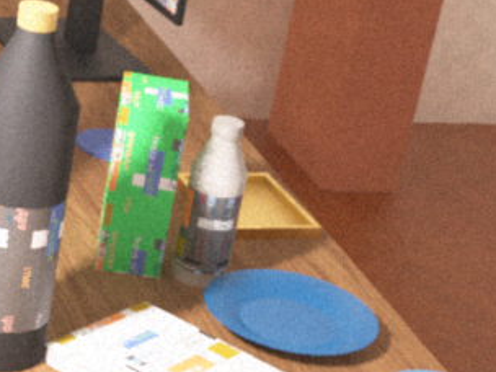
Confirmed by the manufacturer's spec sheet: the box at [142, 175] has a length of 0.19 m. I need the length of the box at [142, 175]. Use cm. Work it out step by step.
Physical size = 19.0 cm (from the question)
There's nothing to calculate: the length is 19.0 cm.
